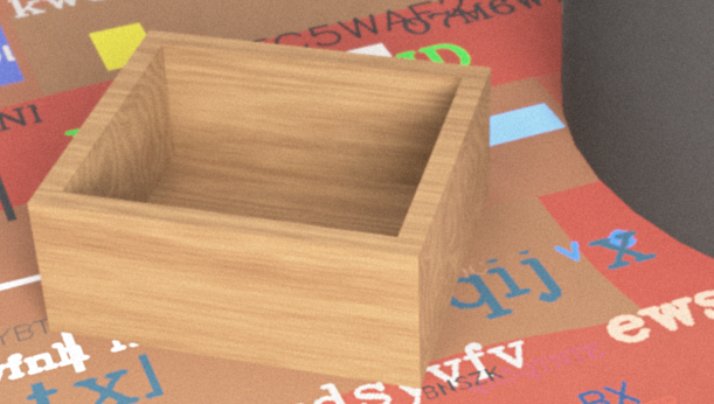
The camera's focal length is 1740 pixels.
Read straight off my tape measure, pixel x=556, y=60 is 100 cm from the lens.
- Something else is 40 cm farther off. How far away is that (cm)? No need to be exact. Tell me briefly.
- Going by the figure you gave, it's 140 cm.
